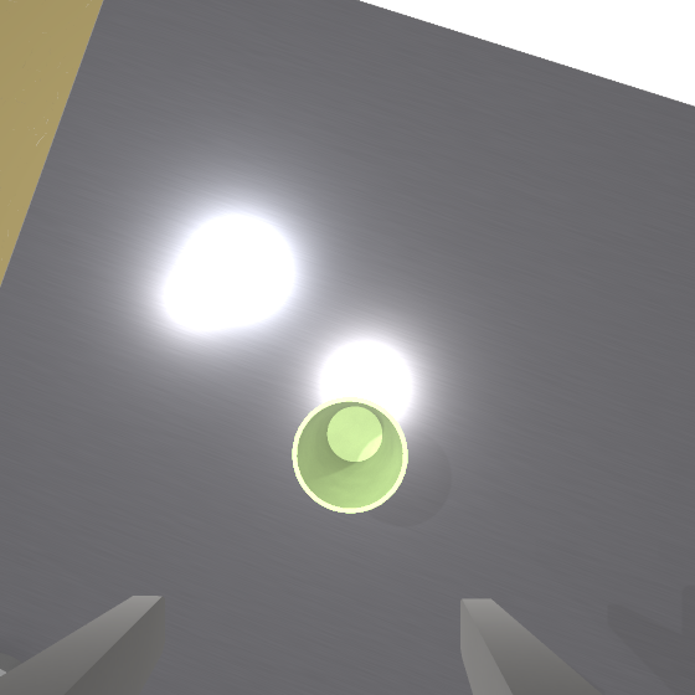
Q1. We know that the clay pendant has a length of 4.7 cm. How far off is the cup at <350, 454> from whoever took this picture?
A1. The camera is 45 cm from the cup at <350, 454>.

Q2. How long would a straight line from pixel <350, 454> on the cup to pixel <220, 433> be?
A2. Looks like 11 cm.

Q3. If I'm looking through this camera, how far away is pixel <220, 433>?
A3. That's 46 cm.

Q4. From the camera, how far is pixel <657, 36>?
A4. 61.5 cm from the camera.

